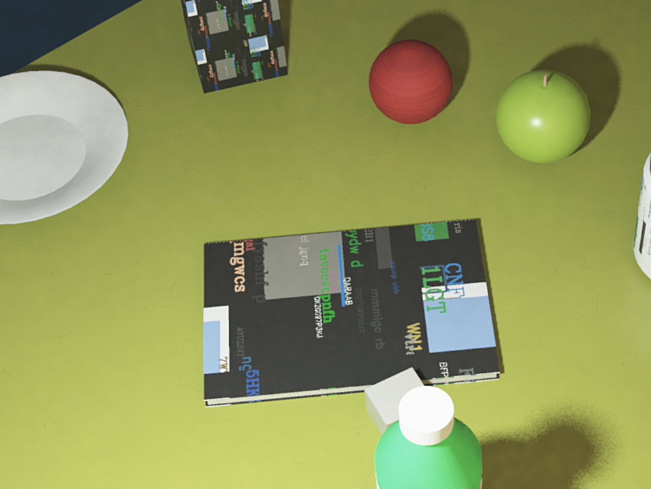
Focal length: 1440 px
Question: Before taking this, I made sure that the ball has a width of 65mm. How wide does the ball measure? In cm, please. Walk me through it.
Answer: Actual span ≈ 6.5 cm (from the question)
Answer: 6.5 cm
